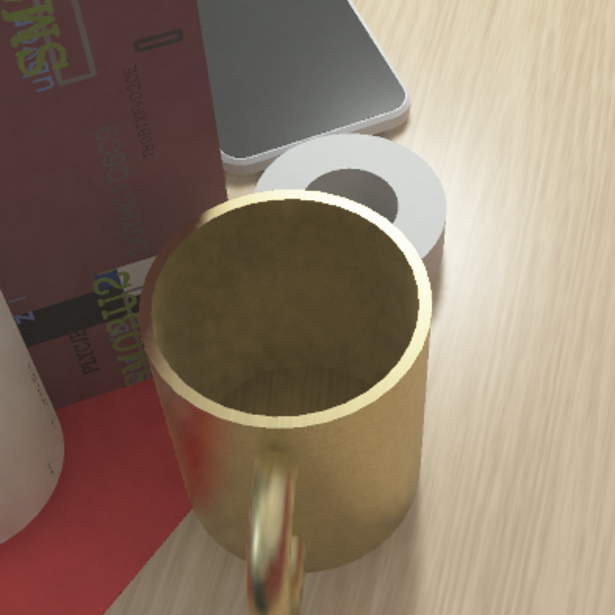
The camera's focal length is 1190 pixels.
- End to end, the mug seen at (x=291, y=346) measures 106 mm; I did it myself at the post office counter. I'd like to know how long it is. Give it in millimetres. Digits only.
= 106
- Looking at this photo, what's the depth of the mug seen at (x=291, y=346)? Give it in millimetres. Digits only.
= 361
